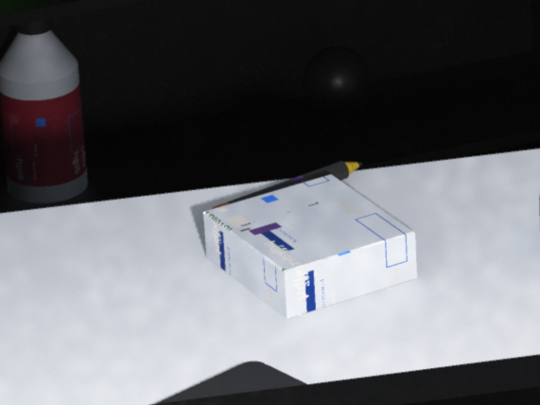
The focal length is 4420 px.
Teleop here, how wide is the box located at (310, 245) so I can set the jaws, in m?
roughly 0.1 m
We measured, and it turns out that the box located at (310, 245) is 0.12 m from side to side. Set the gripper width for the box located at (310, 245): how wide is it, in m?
0.12 m
